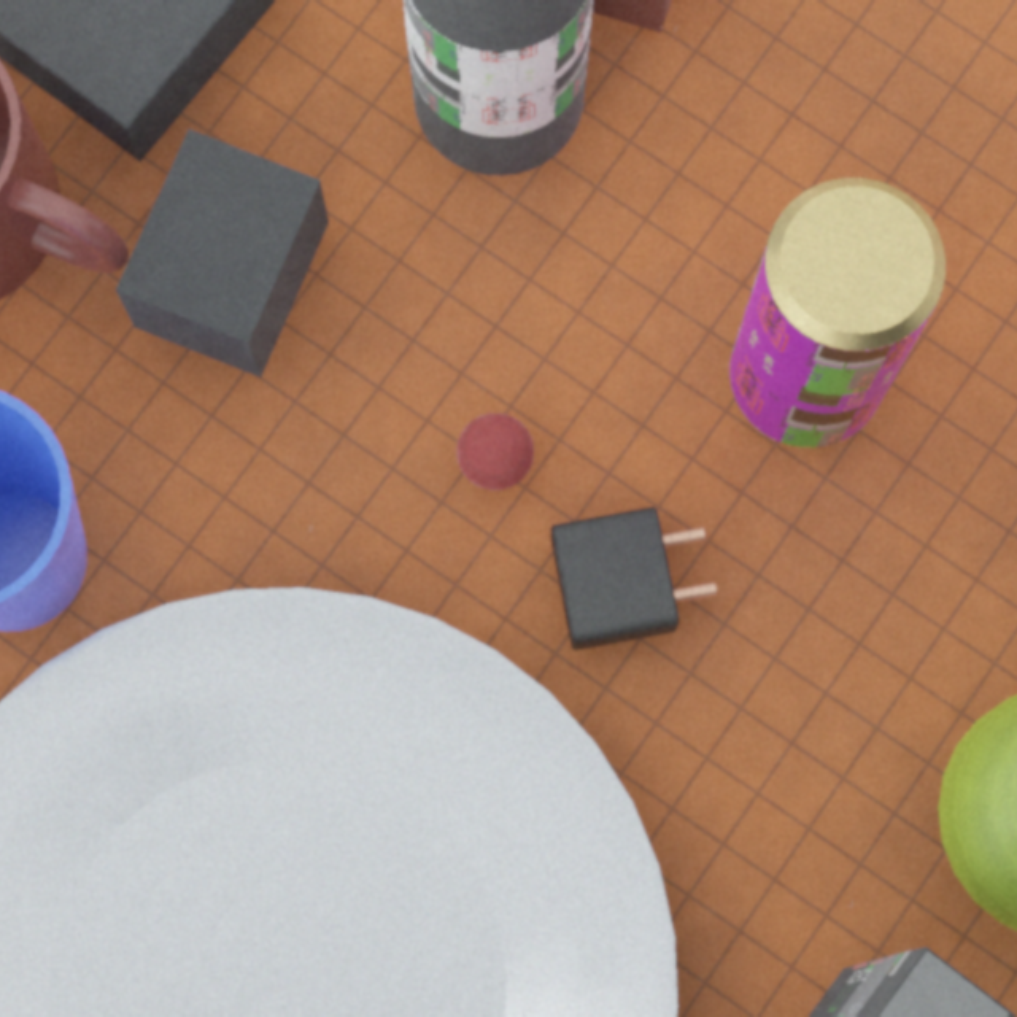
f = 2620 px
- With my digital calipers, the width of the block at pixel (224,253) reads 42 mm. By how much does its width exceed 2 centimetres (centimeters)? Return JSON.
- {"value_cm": 2.2}
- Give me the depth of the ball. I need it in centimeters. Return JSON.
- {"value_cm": 62.7}
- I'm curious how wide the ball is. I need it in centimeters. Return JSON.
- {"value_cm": 1.8}
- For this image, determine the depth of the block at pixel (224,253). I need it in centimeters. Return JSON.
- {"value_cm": 62.2}
